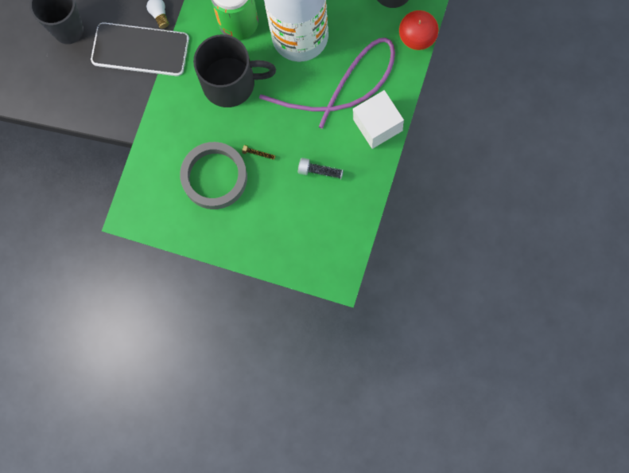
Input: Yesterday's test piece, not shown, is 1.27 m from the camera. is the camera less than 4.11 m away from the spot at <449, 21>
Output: Yes.
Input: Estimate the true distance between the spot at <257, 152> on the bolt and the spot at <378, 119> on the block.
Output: About 0.19 m.
